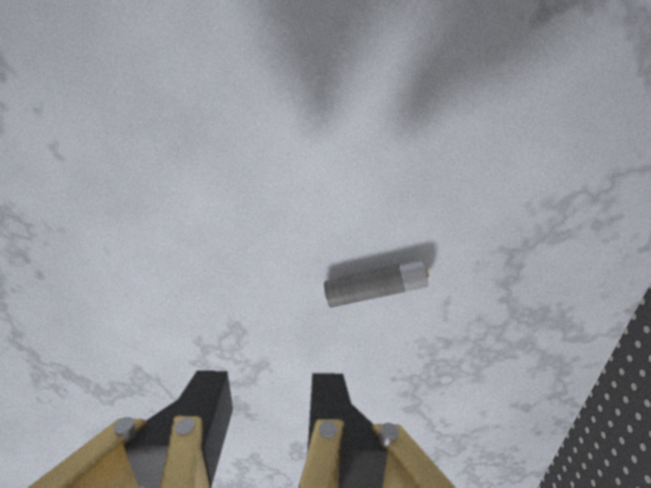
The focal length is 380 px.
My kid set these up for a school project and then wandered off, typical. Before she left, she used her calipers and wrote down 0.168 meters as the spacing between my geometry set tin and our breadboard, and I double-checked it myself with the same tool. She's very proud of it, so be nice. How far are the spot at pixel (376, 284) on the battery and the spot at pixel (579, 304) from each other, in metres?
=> About 0.11 meters.
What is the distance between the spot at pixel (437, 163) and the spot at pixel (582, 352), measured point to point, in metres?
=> About 0.144 meters.
